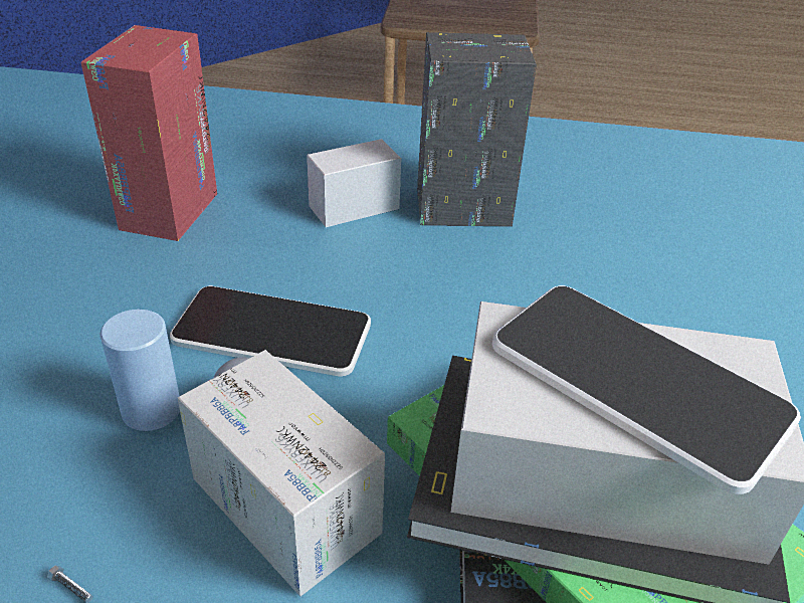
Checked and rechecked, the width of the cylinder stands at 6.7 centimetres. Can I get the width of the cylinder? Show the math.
Physical size ≈ 6.7 cm, as given
So the width is 6.7 cm.
